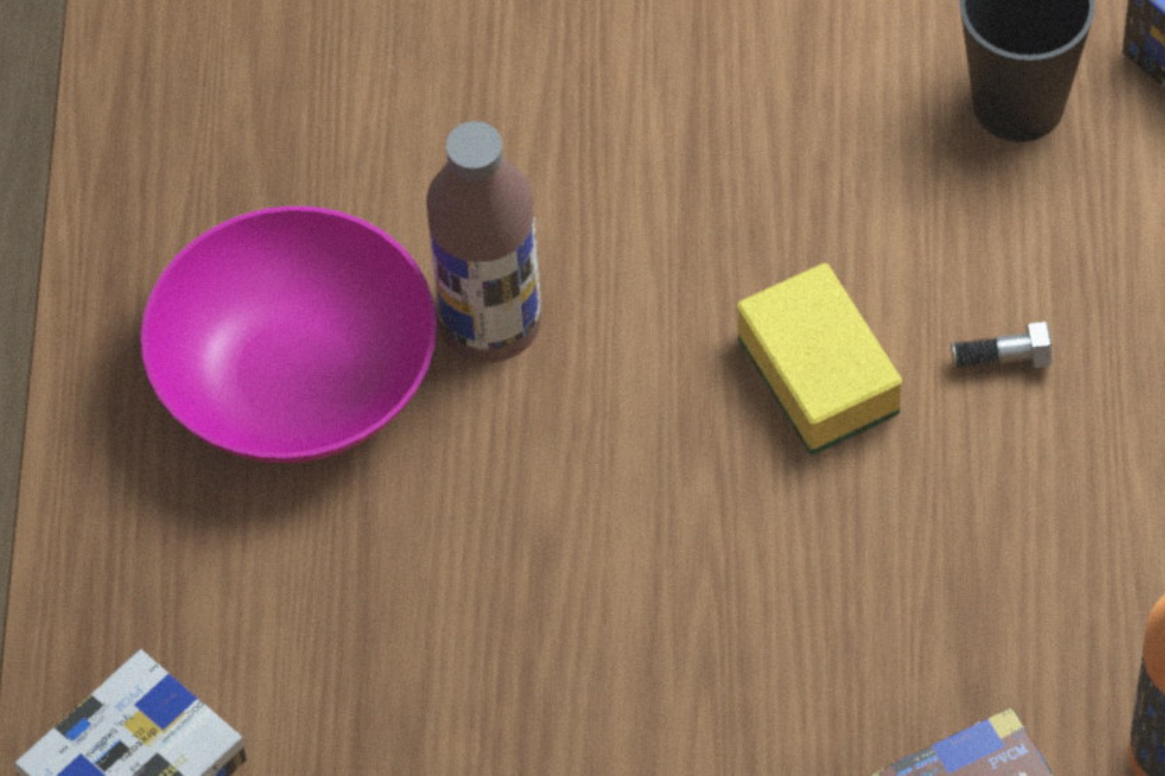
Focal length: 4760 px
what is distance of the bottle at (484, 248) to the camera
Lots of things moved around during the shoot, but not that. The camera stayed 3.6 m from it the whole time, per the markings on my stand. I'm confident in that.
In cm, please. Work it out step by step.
Depth = 360.0 cm (your figure)
Answer: 360.0 cm
